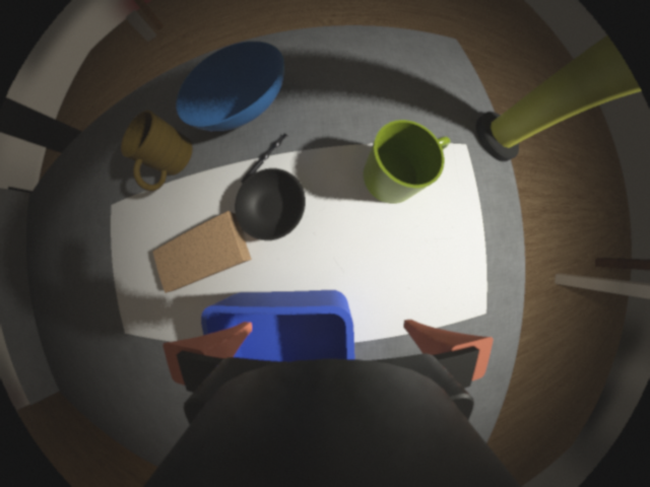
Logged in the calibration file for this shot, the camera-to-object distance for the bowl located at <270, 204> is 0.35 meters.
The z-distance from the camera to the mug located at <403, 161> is 0.343 meters.
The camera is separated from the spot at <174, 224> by 0.363 meters.
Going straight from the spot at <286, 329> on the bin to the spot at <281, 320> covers 0.018 meters.
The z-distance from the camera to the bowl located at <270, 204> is 0.35 meters.
